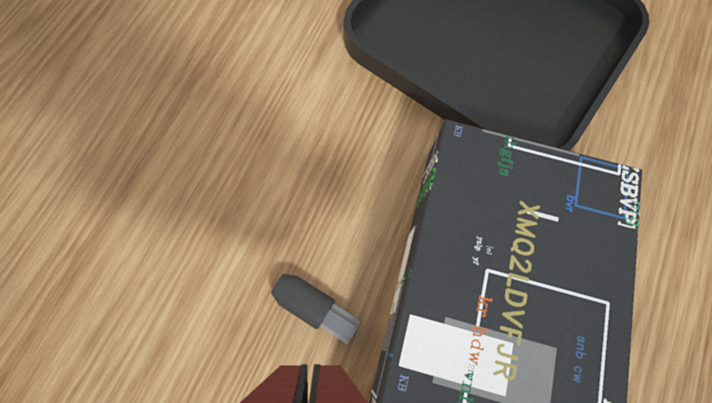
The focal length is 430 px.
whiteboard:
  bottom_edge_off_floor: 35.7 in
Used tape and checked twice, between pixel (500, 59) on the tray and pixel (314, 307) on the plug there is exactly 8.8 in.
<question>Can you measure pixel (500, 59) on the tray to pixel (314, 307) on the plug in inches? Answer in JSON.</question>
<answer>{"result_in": 8.8}</answer>
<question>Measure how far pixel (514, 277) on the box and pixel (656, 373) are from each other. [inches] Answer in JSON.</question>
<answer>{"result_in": 4.9}</answer>
